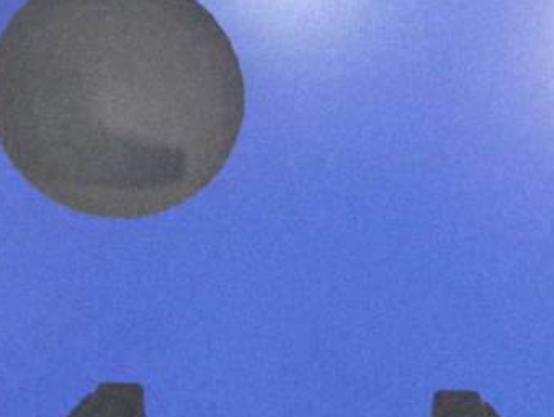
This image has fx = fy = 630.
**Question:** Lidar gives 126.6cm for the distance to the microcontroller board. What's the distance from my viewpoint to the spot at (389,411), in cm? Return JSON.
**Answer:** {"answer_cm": 25.6}

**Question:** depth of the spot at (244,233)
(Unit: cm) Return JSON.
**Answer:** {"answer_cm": 22.6}

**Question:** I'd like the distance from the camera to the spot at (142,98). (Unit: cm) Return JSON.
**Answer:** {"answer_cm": 14.2}

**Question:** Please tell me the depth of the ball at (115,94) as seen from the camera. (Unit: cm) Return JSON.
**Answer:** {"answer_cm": 14}

